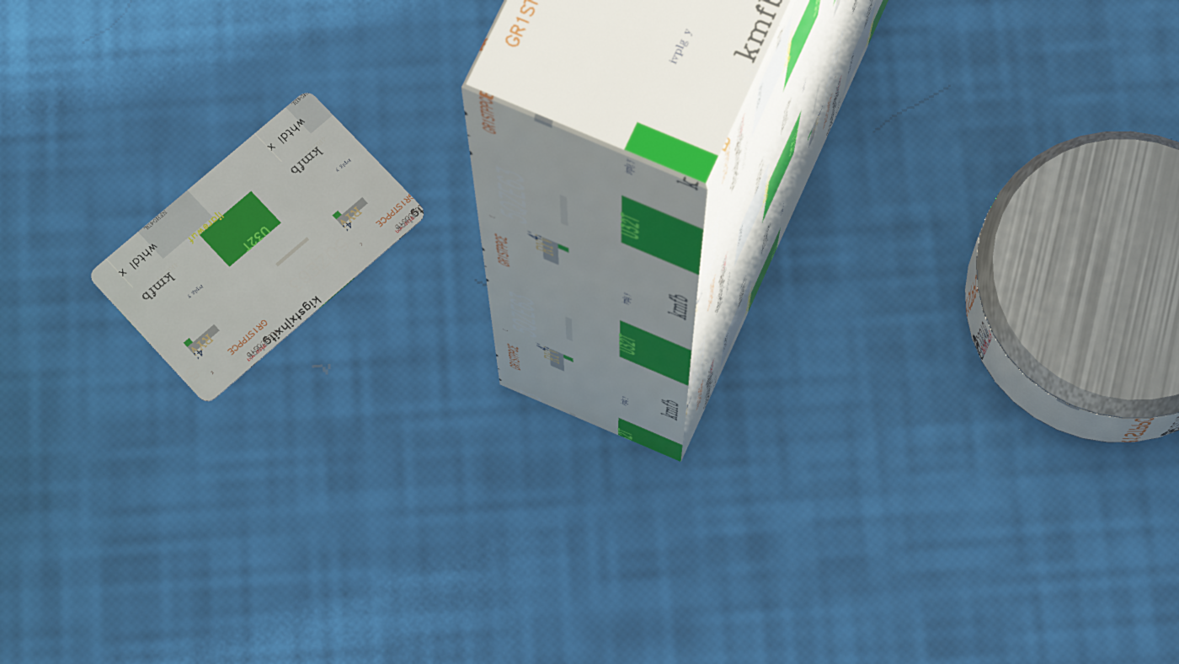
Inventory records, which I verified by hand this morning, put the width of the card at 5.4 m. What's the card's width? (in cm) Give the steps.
5.4 m can't be right, so I'll go by the picture.
Depth ≈ 83.4 cm
Edge pixels: (200, 179), (315, 311)
Span in pixels = √((315 - 200)² + (311 - 179)²) = 175 px
Focal length ≈ 2840 px
Actual span = depth · span in pixels / focal length = 83.4 · 175 / 2840 = 5.1 cm
